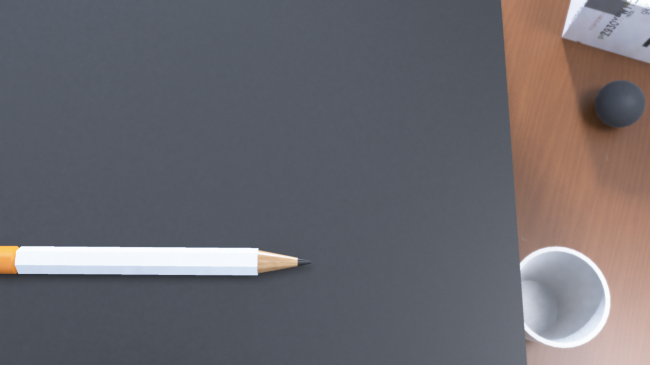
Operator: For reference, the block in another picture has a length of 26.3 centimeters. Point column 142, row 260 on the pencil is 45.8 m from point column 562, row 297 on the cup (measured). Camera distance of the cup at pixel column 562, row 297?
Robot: ~59.5 centimeters
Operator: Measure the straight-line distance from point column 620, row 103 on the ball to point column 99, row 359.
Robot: ~52.1 centimeters
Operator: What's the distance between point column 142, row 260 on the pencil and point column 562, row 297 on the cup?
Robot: Roughly 45.8 centimeters. The 45.8 m figure must have the wrong number or unit.
